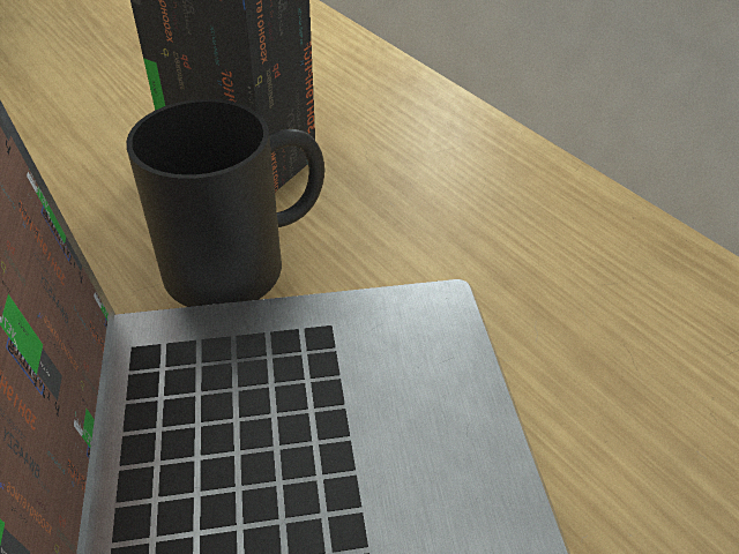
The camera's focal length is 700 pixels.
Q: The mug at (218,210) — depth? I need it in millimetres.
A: 368 mm
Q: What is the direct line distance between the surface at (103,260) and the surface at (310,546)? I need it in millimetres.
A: 242 mm
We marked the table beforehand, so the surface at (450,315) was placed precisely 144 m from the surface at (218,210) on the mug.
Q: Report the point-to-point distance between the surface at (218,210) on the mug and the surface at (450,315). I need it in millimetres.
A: Roughly 144 mm. The 144 m figure must have the wrong number or unit.
